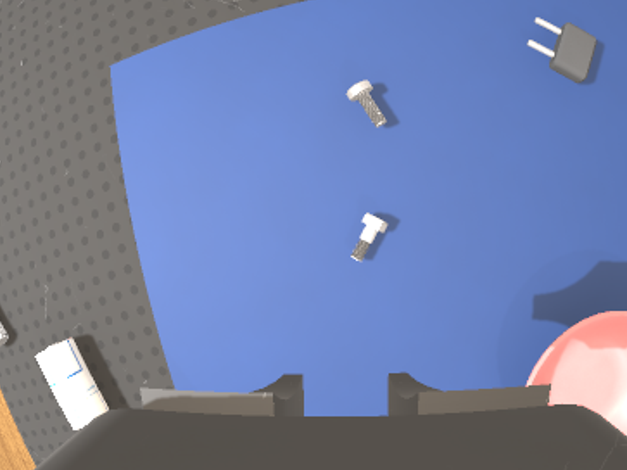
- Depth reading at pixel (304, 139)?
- Roughly 26cm
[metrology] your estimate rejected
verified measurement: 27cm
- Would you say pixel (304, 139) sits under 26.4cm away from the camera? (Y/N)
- N
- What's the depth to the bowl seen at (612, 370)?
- Roughly 24.5cm
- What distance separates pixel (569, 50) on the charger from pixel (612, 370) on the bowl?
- Roughly 22.4cm
